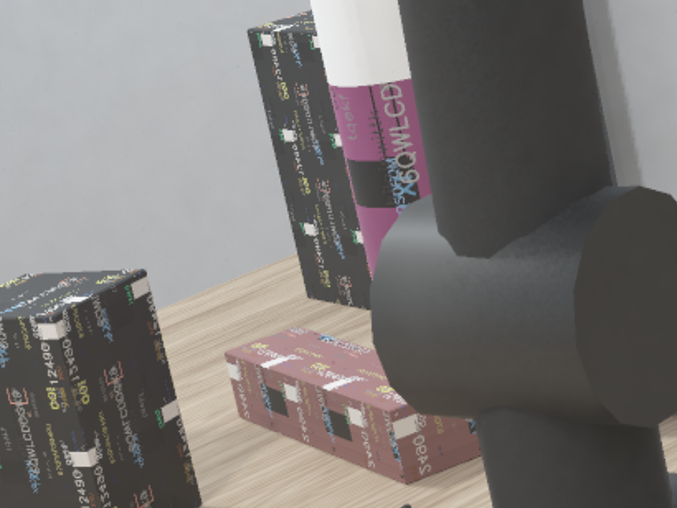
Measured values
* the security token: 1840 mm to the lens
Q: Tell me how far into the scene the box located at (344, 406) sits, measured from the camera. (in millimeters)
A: 1233 mm
